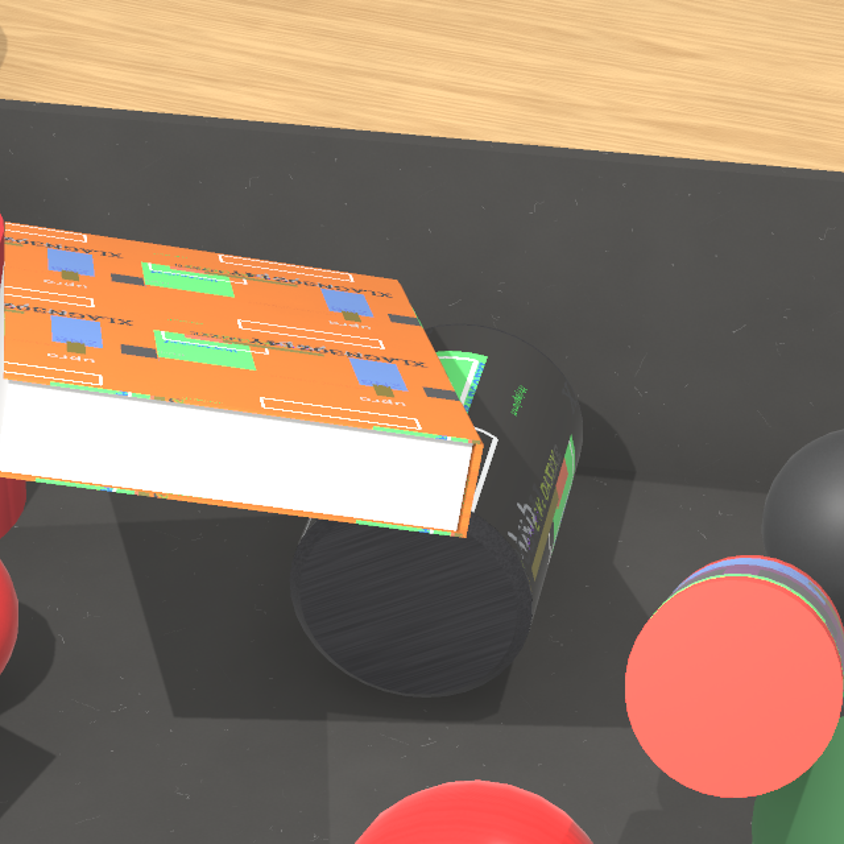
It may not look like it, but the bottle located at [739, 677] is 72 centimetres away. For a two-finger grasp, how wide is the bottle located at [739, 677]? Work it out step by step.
Depth = 72.0 cm (given)
Opposite edges: (660, 606), (824, 750)
Span in pixels = √((824 − 660)² + (750 − 606)²) = 218 px
Focal length ≈ 3080 px
Actual span = depth × span in pixels / focal length = 72.0 × 218 / 3080 = 5.1 cm
